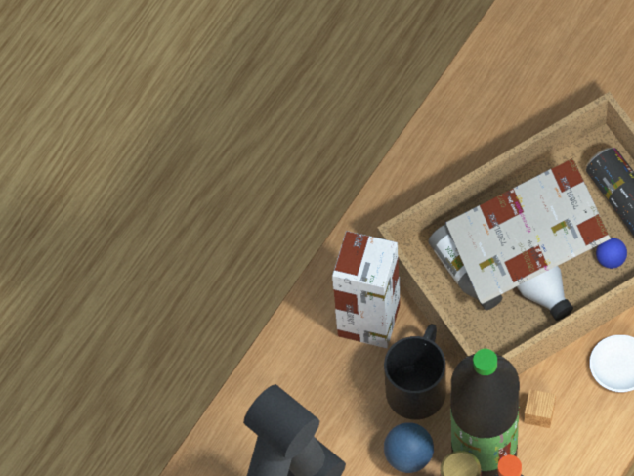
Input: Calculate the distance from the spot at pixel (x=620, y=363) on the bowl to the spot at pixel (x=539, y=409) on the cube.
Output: 0.14 m.
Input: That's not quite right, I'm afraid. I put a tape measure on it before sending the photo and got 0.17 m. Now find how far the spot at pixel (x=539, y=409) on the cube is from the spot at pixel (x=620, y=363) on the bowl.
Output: 0.17 m.
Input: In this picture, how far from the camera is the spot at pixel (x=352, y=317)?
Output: 5.41 m.
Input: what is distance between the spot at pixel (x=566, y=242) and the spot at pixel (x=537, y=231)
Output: 0.06 m.
